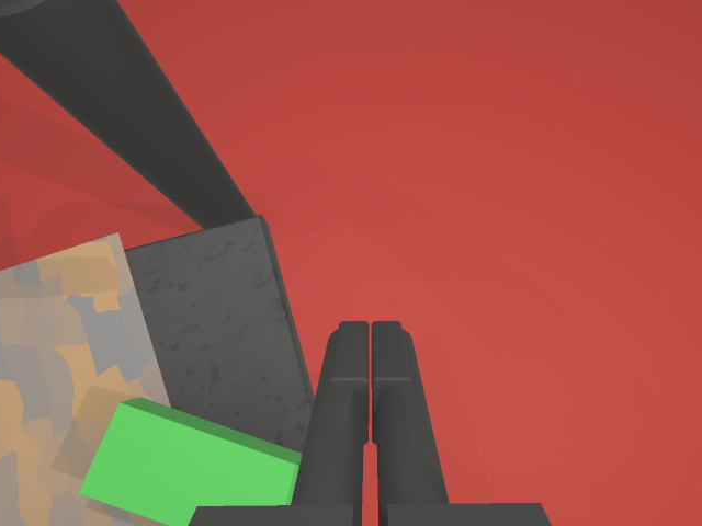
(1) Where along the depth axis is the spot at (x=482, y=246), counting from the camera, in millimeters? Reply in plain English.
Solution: The spot at (x=482, y=246) is at a depth of 936 millimetres.
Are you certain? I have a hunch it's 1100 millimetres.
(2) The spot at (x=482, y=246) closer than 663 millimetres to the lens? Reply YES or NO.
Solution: NO.
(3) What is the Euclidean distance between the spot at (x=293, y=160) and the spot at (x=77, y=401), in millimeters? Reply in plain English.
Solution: The Euclidean distance from the spot at (x=293, y=160) to the spot at (x=77, y=401) measures 764 millimetres.
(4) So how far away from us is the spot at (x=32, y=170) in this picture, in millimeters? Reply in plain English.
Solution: The distance between the lens and the spot at (x=32, y=170) is 948 millimetres.
